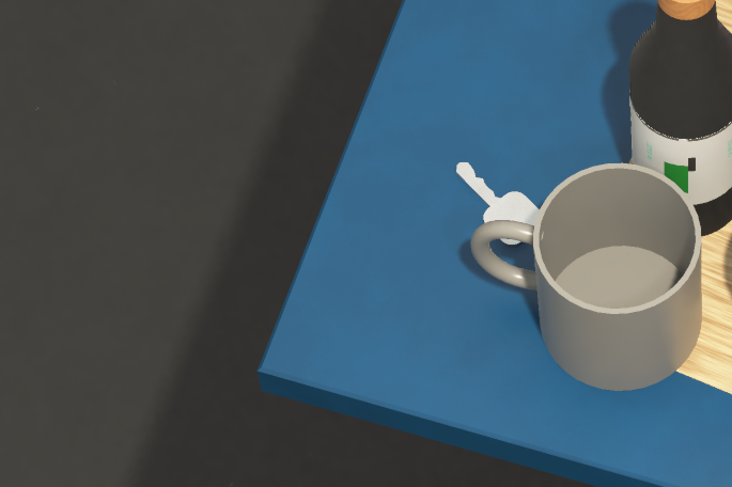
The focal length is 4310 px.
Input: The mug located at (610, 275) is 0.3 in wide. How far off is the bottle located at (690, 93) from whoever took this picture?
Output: 7.2 ft
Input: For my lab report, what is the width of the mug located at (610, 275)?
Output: I think there's been a mix-up: it looks like 0.3 ft, not 0.3 in.
